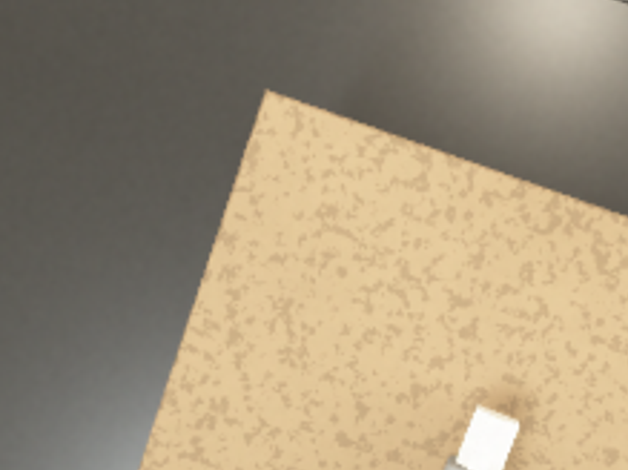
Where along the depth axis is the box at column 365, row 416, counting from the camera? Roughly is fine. 27 cm
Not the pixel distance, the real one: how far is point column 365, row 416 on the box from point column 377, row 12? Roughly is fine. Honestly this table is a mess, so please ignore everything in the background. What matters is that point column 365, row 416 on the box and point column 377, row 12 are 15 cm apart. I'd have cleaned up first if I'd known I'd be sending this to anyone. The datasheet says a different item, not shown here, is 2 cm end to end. 15 cm
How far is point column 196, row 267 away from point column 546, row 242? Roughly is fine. 14 cm
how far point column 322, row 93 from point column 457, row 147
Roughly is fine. 5 cm
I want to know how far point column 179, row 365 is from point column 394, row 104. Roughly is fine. 12 cm
